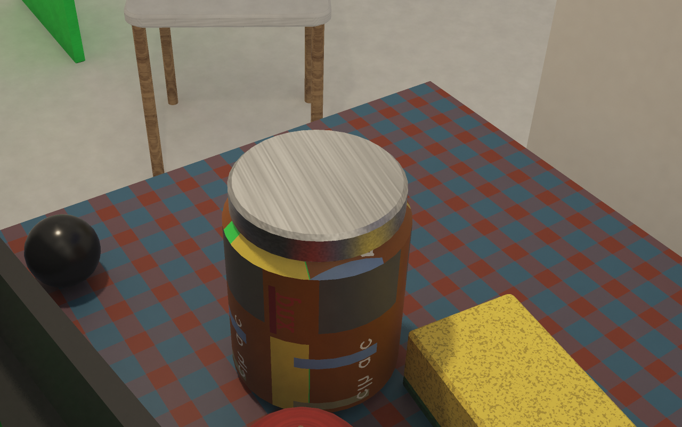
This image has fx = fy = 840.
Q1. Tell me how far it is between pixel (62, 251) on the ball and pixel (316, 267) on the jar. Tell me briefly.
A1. 16.7 cm

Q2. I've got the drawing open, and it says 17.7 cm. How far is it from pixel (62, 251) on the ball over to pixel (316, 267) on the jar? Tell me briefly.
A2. According to the information above, 17.7 cm.

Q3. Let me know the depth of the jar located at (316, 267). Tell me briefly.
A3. It's 36.3 cm away.

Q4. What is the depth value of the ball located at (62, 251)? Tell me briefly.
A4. 46.6 cm from the camera.

